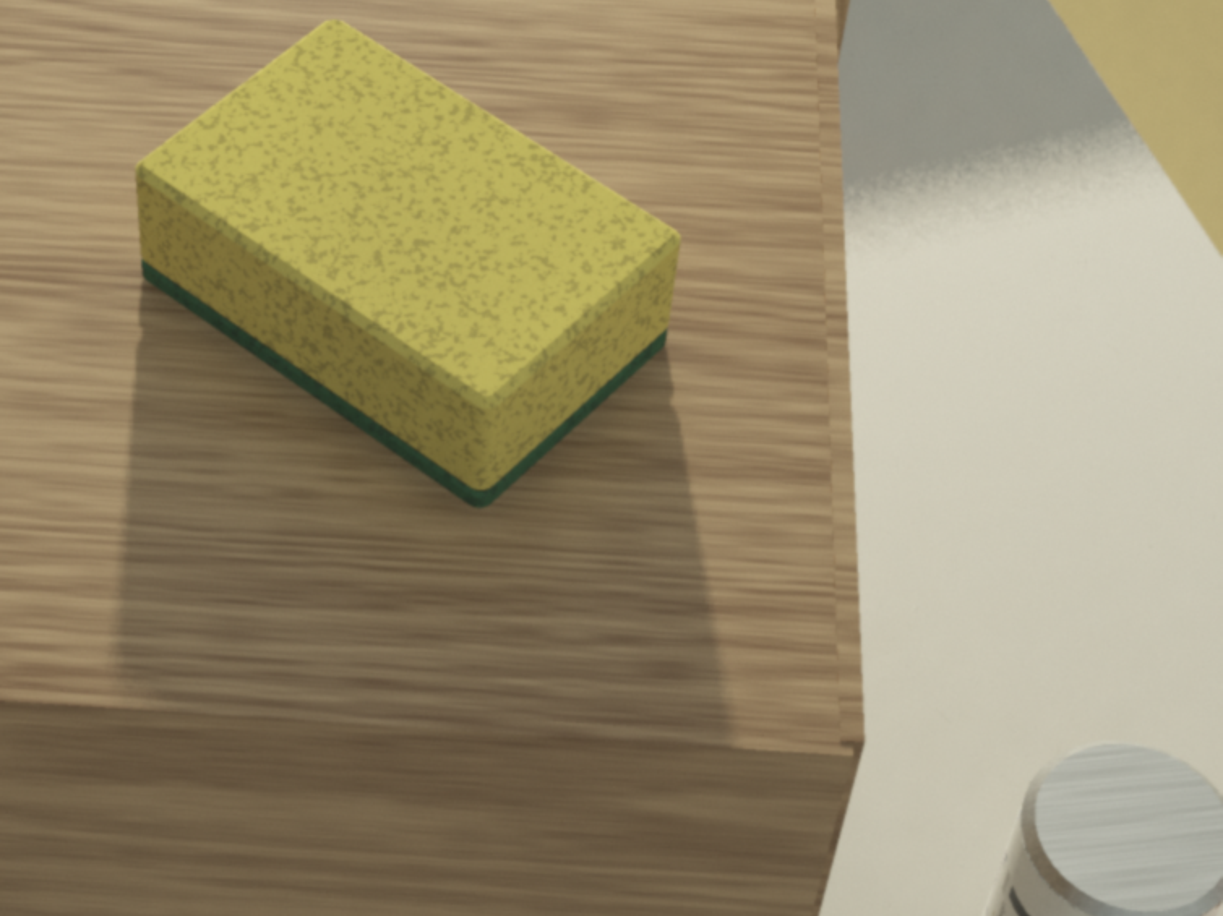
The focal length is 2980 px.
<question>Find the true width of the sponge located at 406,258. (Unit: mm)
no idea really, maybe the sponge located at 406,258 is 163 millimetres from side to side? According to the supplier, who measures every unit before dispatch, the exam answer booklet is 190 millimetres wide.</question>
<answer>80 mm</answer>
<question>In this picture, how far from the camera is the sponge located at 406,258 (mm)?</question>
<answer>690 mm</answer>
